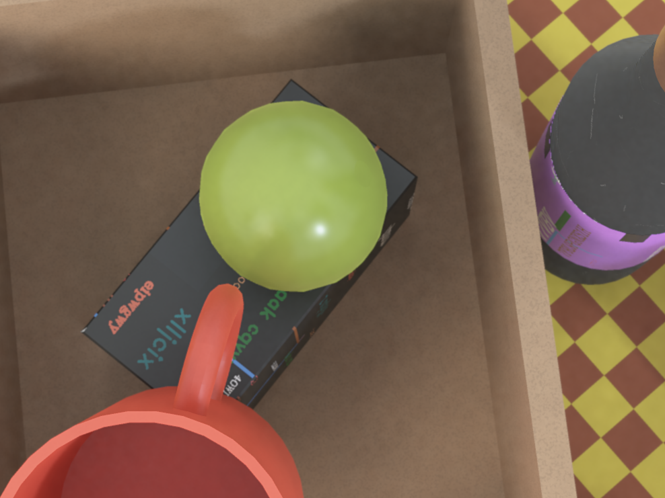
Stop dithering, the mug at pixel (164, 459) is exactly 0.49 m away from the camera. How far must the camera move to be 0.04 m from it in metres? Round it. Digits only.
0.45
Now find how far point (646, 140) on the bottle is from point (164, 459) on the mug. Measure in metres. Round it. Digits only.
0.17
